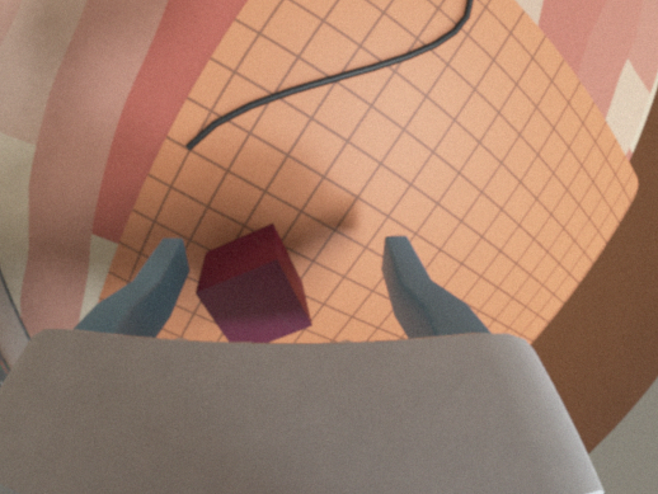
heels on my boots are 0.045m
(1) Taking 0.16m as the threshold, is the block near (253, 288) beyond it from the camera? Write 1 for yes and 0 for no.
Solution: 0
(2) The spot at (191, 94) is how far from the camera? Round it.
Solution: ~0.12m
